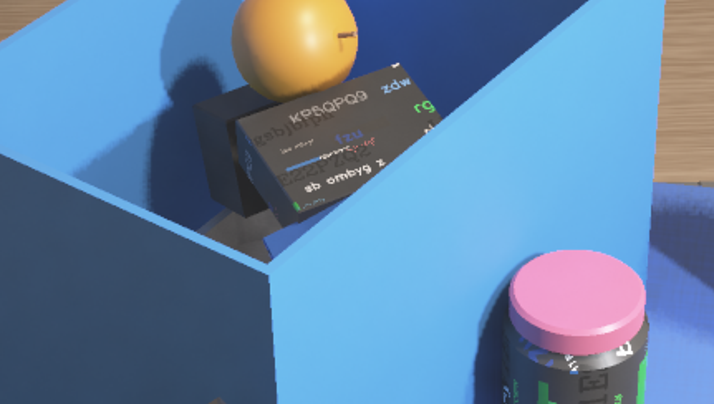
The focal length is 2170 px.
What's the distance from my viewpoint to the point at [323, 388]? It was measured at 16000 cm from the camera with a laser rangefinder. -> It looks closer to 88.9 cm, so I'd double-check that 16000 cm.
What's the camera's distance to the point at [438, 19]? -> 112.3 cm.
